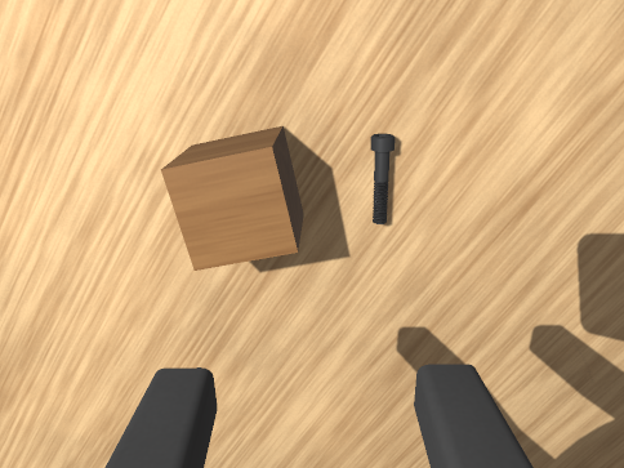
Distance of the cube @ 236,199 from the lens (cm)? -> 13.4cm
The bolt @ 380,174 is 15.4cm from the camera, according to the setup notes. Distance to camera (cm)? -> 15.4cm
